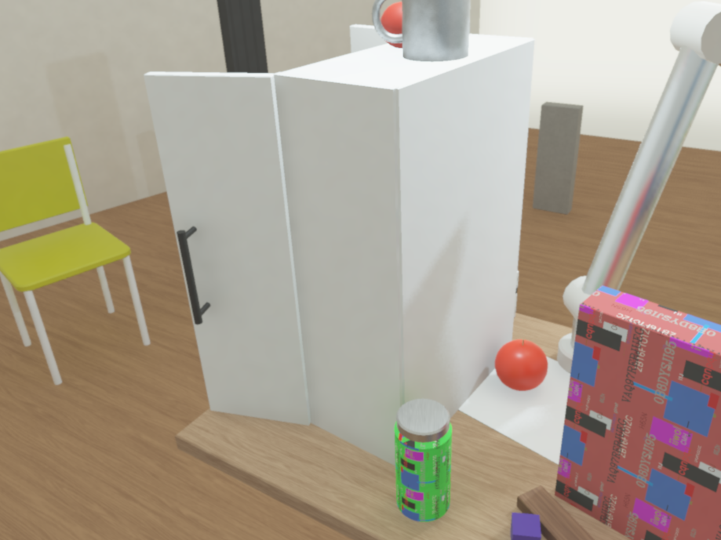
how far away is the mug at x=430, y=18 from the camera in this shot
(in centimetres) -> ~71.7 cm
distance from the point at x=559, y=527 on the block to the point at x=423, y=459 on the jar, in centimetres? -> ~18.3 cm
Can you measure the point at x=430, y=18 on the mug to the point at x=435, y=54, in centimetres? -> ~4 cm
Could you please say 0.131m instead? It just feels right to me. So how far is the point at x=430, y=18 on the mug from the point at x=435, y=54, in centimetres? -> ~4 cm
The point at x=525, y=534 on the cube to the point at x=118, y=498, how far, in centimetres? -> ~169.3 cm
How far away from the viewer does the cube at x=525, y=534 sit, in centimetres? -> ~73 cm
